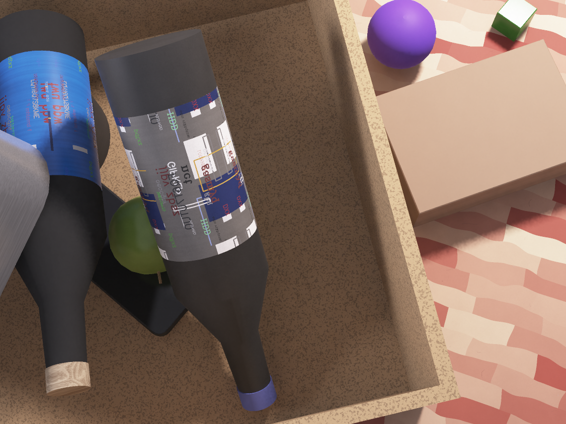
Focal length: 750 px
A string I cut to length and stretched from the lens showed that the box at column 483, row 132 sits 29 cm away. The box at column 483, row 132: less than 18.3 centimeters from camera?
no
